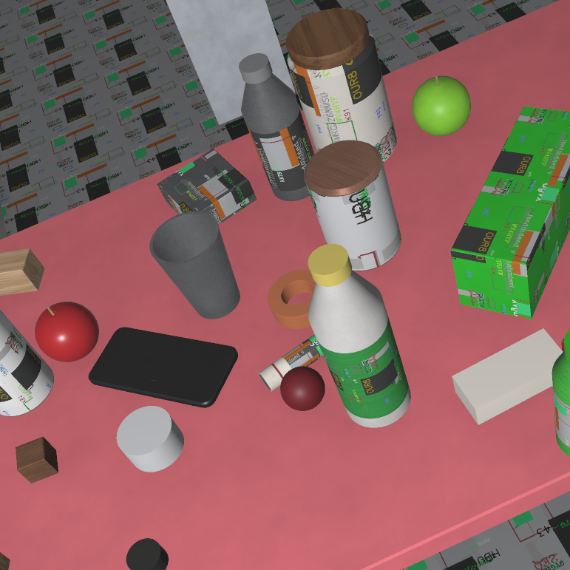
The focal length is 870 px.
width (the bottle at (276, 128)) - 0.055 meters
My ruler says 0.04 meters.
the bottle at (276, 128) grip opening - 0.04 meters
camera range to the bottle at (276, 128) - 0.637 meters
